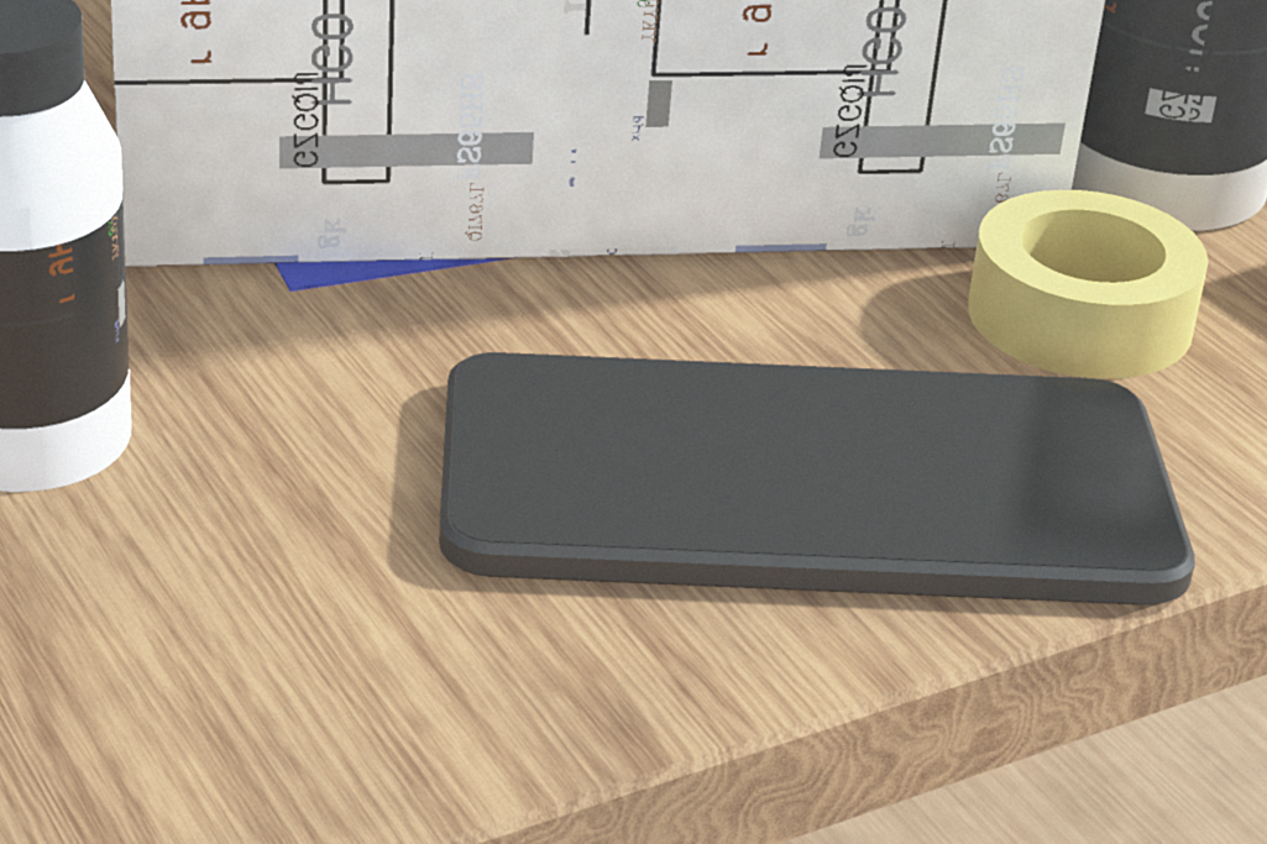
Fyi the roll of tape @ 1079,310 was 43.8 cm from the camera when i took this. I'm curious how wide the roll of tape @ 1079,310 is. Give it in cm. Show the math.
Depth = 43.8 cm, as given
Endpoints: (974, 264), (1198, 304)
Span in the image = √((1198 - 974)² + (304 - 264)²) = 228 px
Focal length ≈ 2730 px
True span = depth × span in the image / focal length = 43.8 × 228 / 2730 = 3.7 cm
